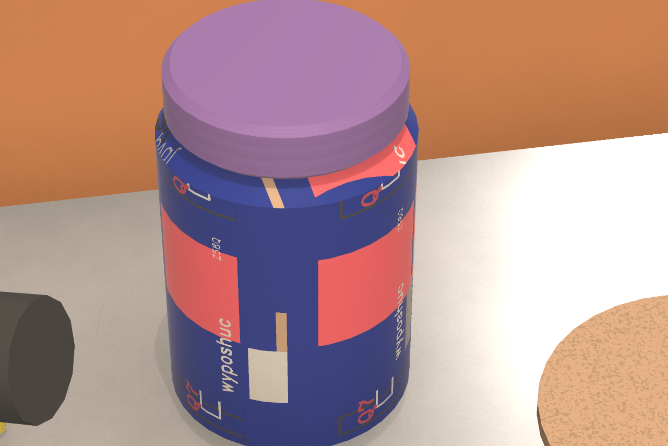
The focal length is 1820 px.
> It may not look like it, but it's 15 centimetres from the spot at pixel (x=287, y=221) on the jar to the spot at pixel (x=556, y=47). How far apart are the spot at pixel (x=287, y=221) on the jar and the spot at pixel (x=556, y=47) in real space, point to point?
15 centimetres
